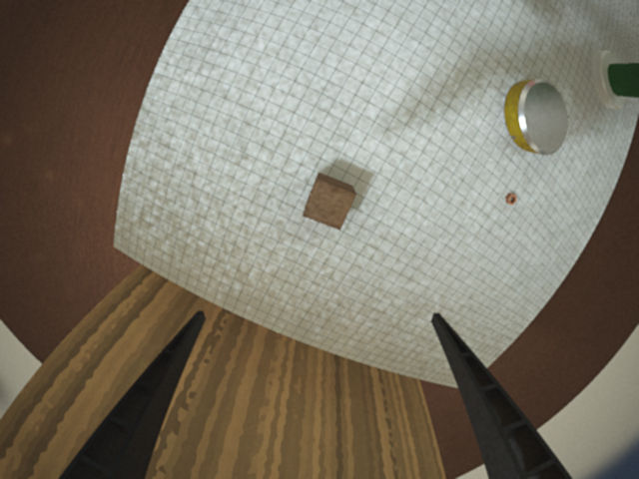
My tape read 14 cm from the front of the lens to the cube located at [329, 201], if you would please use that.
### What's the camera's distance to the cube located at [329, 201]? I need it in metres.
0.14 meters.

